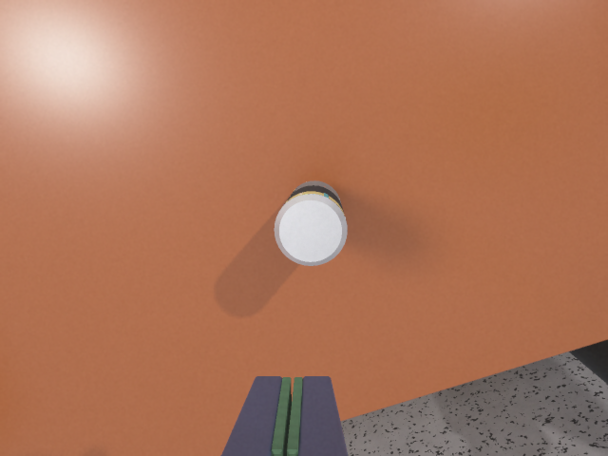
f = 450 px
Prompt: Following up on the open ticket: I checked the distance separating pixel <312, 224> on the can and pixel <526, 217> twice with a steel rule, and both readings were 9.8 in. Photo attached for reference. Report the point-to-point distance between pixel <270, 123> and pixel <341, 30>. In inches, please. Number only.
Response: 4.3

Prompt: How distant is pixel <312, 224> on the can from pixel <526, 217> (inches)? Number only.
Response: 9.8

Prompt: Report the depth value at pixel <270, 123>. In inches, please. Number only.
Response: 17.3

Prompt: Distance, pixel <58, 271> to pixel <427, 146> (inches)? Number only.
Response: 15.9

